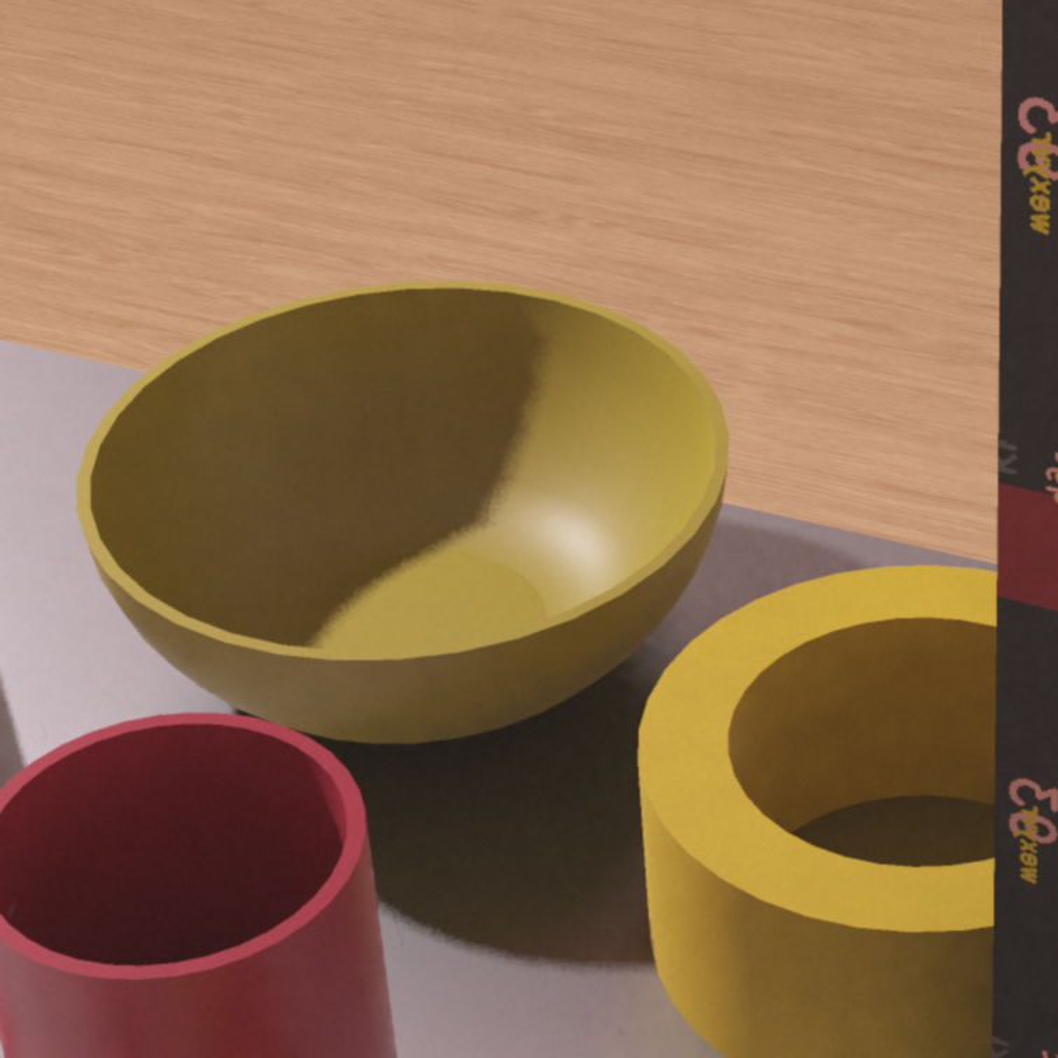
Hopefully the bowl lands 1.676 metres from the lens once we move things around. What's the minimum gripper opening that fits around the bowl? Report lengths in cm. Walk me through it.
Distance: about 74.7 cm
Opposite edges: (77, 512), (719, 512)
Apparent size = 719 - 77 = 642 px
Focal length: about 3490 px
Real size = distance * apparent size / focal length = 74.7 * 642 / 3490 = 13.7 cm
